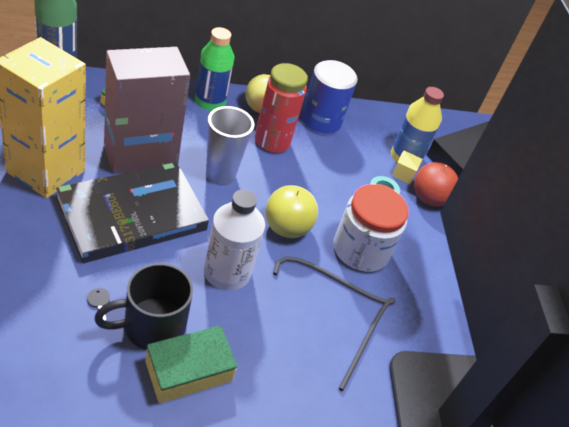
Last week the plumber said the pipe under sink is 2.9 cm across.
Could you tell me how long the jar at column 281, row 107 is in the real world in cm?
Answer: 14.9 cm
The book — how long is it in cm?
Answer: 17.8 cm
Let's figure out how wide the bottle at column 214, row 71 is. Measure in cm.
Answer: 5.1 cm
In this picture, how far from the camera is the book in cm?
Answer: 95 cm
